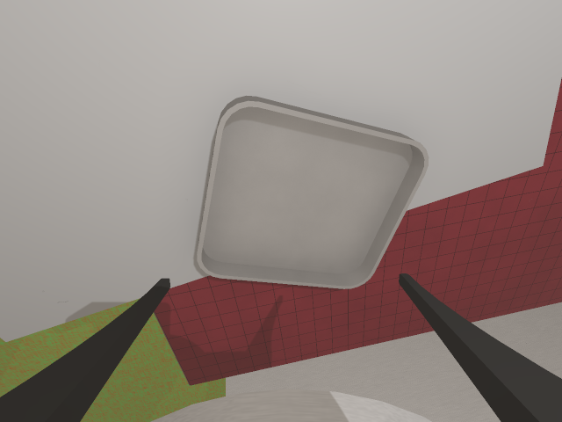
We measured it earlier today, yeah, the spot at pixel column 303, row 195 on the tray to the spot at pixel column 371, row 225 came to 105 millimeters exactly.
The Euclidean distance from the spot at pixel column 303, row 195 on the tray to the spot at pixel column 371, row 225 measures 105 millimeters.
